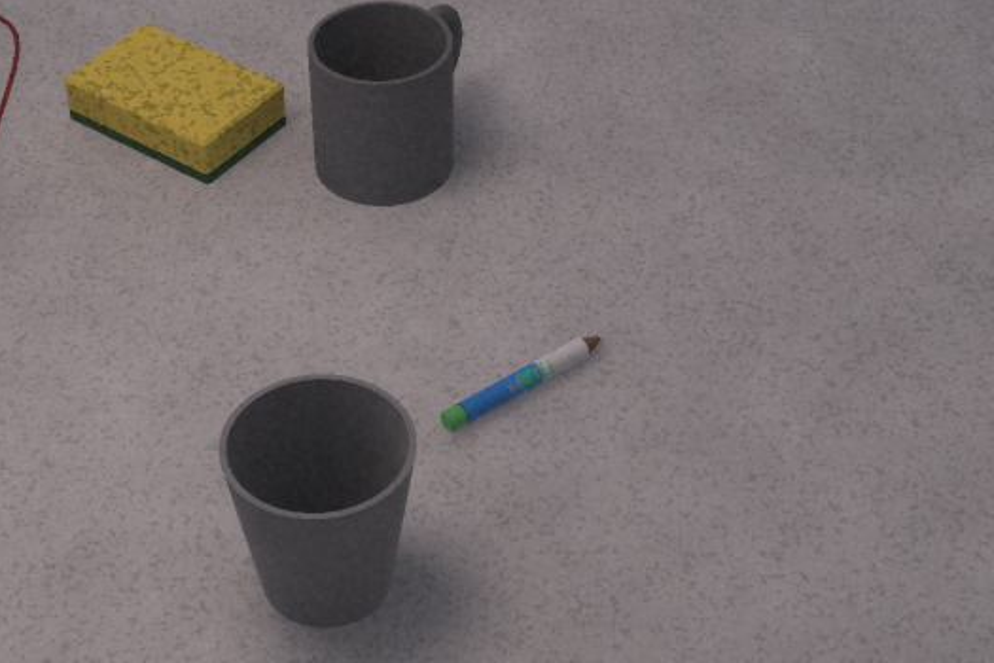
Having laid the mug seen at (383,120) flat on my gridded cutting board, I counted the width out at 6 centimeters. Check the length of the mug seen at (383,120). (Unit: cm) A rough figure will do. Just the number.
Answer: 9
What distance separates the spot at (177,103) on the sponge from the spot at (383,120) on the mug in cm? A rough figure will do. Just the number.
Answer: 11
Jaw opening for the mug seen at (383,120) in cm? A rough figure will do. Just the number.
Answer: 6
